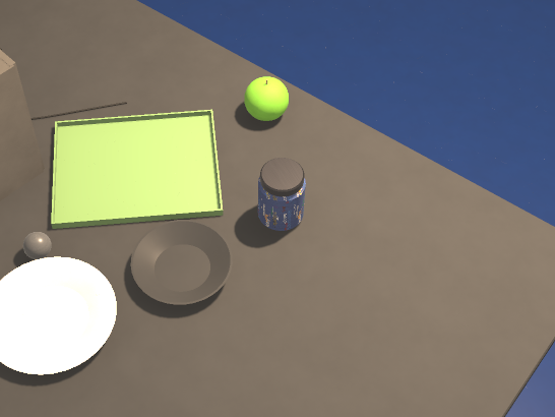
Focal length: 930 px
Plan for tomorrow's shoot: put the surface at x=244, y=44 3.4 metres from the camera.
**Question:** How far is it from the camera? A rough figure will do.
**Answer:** approximately 2.8 metres

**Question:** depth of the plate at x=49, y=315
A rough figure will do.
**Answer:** approximately 1.3 metres

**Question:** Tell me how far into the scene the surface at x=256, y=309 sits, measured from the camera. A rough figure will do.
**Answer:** approximately 1.3 metres

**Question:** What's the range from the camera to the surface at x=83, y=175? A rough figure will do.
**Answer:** approximately 1.4 metres

